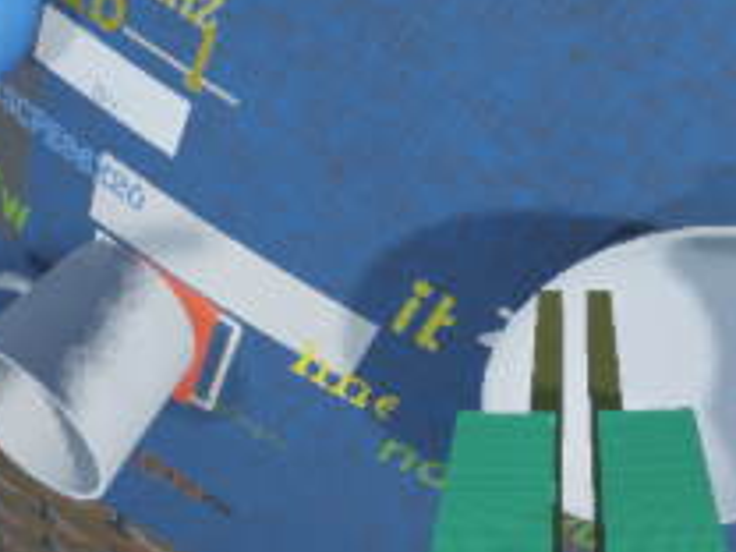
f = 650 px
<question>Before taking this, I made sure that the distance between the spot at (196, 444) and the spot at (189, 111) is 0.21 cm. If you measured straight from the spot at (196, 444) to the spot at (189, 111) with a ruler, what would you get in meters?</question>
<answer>I think there's been a mix-up: it looks like 0.208 metres, not 0.21 cm.</answer>
